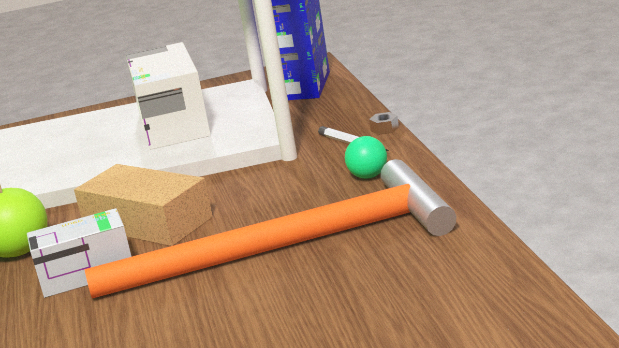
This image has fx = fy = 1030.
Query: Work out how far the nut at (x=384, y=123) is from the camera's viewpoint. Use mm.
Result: roughly 1061 mm
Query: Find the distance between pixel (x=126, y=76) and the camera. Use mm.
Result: roughly 4107 mm
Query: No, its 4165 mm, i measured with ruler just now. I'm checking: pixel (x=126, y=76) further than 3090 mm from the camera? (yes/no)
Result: yes
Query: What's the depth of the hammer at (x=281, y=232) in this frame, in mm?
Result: roughly 872 mm
